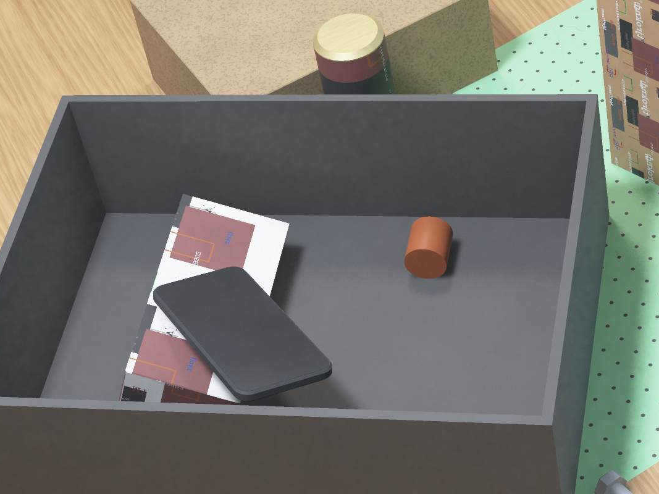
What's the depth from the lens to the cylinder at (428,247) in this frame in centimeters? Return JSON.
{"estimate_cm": 149}
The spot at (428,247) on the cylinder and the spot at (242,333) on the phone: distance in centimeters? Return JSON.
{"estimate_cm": 17}
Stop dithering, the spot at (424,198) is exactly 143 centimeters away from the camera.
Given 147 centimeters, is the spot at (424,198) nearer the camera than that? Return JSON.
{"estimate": true}
